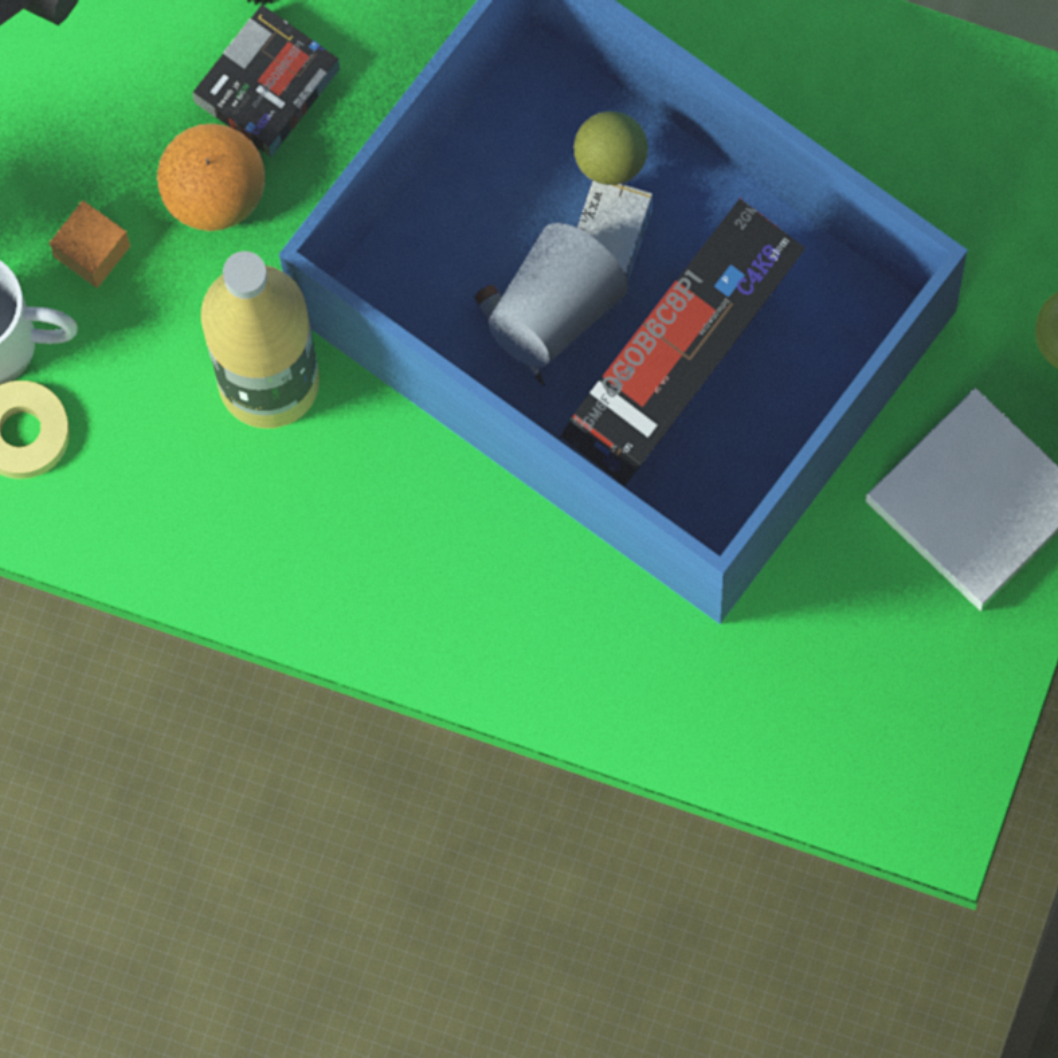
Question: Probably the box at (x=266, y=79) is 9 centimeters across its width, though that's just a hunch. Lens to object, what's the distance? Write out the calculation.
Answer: Real span ≈ 7.7 cm
Edge pixels: (226, 48), (305, 110)
Span in the image = √((305 - 226)² + (110 - 48)²) = 100 px
Focal length ≈ 6420 px
Distance from the camera = focal length × real span / span in the image = 6420 × 7.7 / 100 = 494.3 cm
